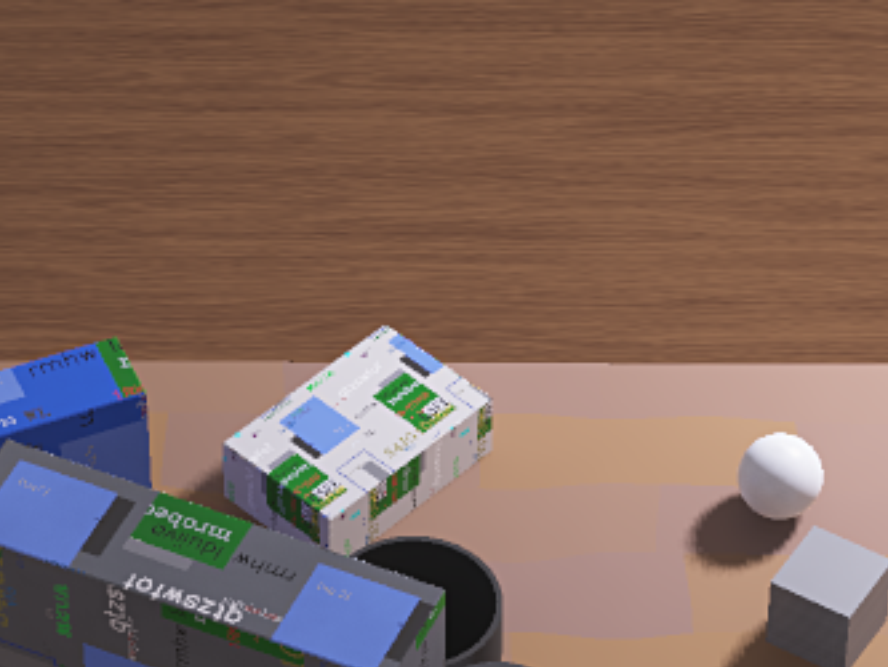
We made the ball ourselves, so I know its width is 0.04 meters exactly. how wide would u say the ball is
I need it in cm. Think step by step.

Actual size = 4.0 cm (given)
So the width is 4.0 cm.
